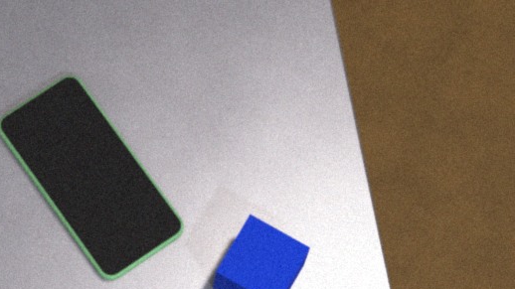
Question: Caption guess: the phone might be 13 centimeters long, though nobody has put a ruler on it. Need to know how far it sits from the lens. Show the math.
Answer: True span ≈ 15.1 cm
Endpoints: (33, 96), (148, 257)
Span in the image = sqrt((148 - 33)^2 + (257 - 96)^2) = 198 px
Focal length ≈ 2040 px
Depth = focal length * true span / span in the image = 2040 * 15.1 / 198 = 155.6 cm
